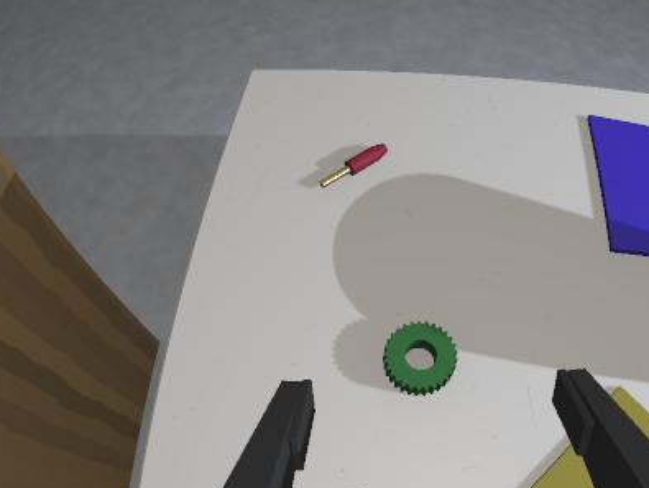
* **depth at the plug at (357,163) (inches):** 9.7
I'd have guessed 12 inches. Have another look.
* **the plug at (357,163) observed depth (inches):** 9.7
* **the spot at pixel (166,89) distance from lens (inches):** 50.4
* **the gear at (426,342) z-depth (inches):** 7.5
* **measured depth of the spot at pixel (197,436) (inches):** 7.3
